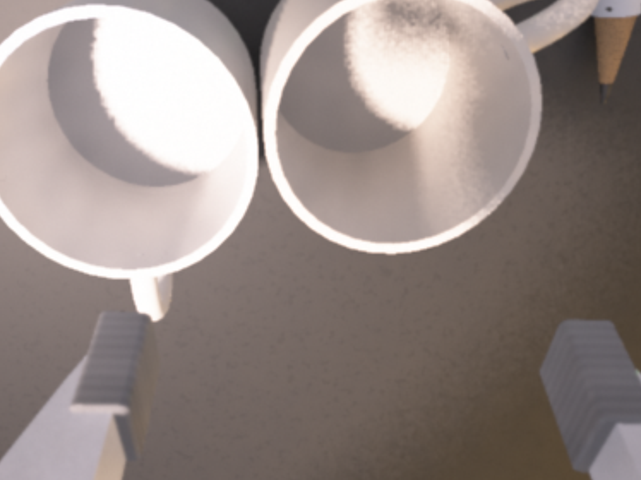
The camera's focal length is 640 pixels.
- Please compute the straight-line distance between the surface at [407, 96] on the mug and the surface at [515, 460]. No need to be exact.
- 10 in.
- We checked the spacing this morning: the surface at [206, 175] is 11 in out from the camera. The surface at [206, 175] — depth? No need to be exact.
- 11 in.
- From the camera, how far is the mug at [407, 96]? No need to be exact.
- 11 in.
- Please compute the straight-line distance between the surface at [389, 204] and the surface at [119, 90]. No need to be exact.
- 5 in.
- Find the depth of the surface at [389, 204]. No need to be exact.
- 9 in.
